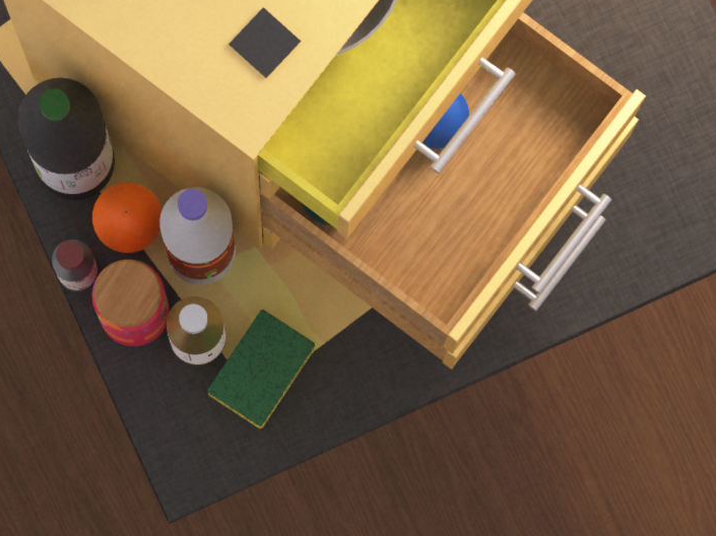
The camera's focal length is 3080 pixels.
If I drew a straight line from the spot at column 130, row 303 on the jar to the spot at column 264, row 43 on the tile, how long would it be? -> 0.45 meters
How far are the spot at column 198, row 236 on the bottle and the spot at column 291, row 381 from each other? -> 0.26 meters
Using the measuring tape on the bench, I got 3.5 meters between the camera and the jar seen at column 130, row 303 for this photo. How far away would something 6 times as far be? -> 21 meters
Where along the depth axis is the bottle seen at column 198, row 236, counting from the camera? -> 3.43 meters
